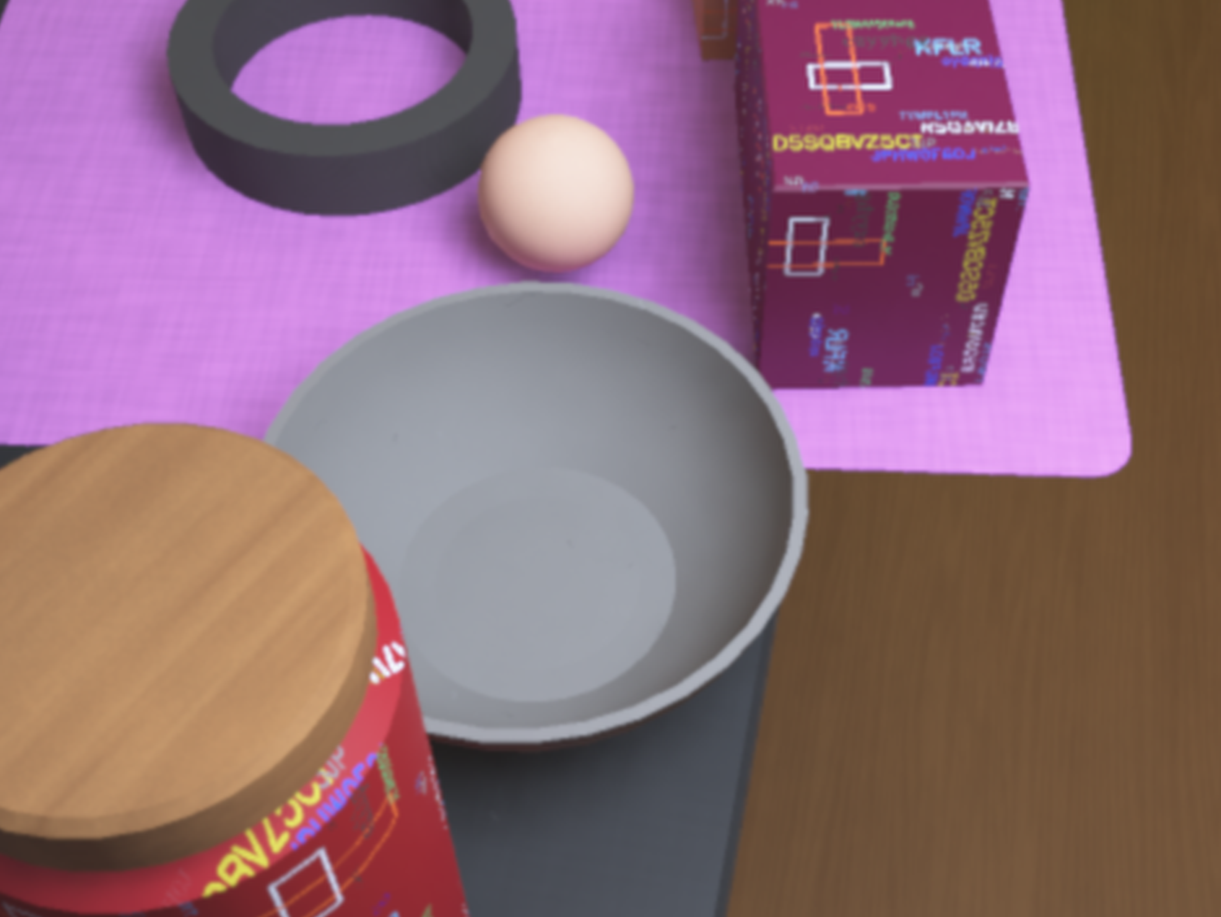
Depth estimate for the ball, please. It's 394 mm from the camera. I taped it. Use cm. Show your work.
Distance ≈ 39.4 cm (given)
There's nothing to calculate: the depth is 39.4 cm.
